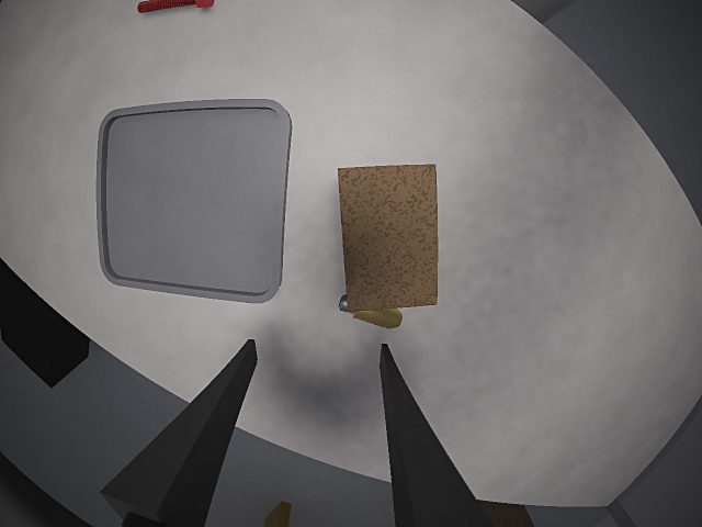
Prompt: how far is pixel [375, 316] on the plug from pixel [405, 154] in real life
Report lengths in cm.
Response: approximately 13.2 cm

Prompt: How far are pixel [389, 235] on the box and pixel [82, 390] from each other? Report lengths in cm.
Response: approximately 225.6 cm

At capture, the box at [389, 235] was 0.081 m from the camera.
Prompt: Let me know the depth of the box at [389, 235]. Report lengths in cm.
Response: 8.1 cm

